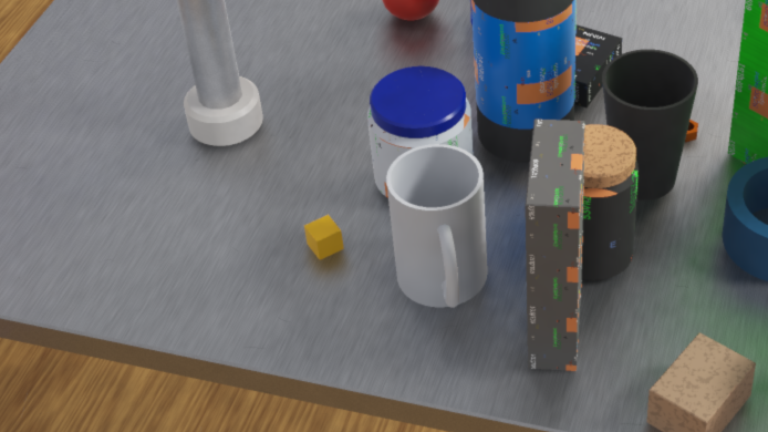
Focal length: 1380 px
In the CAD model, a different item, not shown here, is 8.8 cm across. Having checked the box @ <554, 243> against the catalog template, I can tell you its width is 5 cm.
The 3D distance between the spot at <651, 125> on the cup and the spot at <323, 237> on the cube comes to 37 cm.
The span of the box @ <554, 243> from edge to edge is 5 cm.
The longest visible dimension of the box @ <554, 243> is 25 cm.
